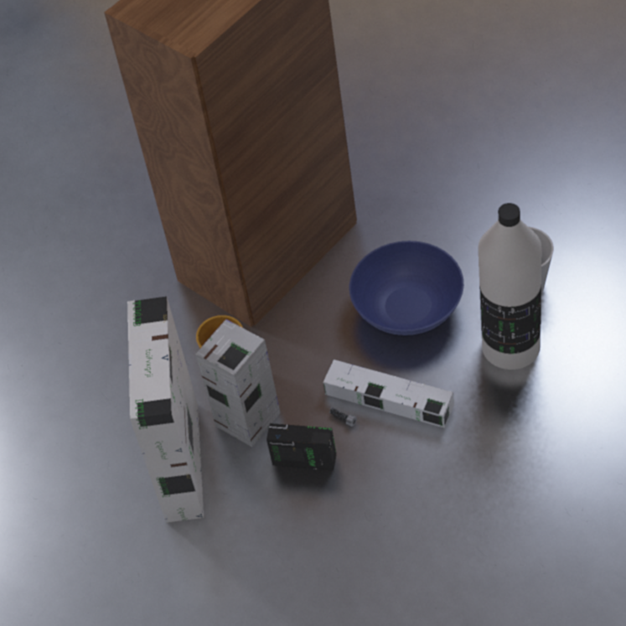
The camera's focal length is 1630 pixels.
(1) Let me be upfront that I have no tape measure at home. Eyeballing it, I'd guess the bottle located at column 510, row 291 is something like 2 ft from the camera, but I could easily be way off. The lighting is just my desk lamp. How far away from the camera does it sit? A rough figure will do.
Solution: about 7 ft
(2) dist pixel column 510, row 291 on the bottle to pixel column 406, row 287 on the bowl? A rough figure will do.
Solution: about 1 ft
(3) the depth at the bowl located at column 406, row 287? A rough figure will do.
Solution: about 8 ft
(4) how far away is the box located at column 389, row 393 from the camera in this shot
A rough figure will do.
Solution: about 8 ft
